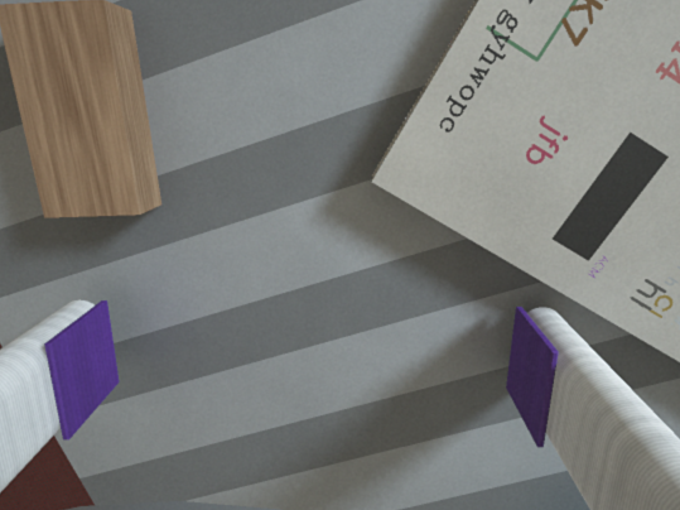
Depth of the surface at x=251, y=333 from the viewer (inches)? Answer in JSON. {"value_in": 4.7}
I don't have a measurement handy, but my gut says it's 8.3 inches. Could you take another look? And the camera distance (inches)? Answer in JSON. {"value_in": 4.7}
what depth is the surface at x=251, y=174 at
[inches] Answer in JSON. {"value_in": 4.2}
